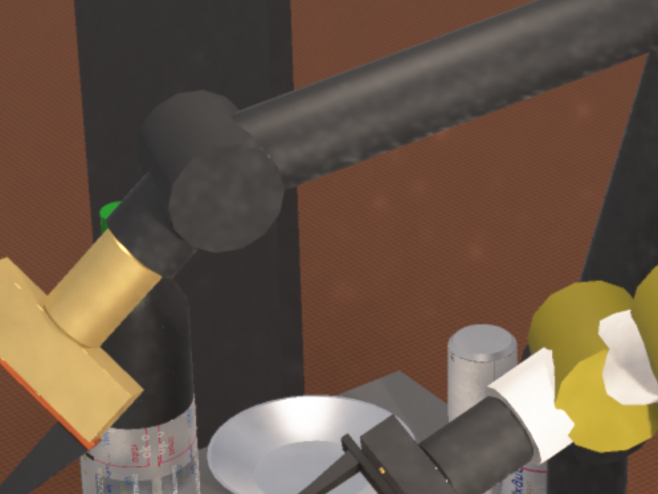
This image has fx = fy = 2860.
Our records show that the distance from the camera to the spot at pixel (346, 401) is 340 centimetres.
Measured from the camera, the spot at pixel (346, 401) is 340 centimetres away.
